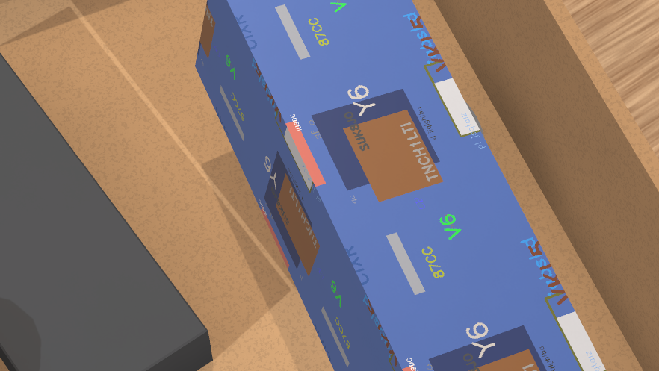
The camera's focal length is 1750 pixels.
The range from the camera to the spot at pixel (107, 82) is 81 cm.
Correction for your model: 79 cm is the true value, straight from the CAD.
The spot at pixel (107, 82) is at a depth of 79 cm.
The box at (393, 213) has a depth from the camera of 64 cm.
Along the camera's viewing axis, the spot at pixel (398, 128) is 65 cm out.
